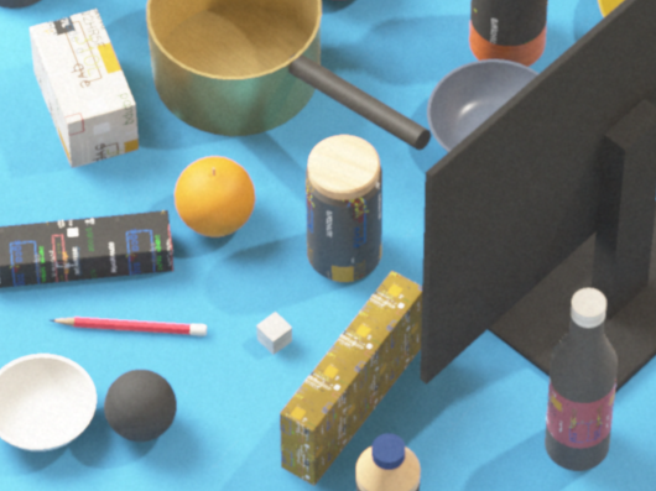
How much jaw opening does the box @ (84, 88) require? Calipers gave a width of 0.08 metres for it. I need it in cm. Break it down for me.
Actual size = 8.0 cm (from the question)
Answer: 8.0 cm
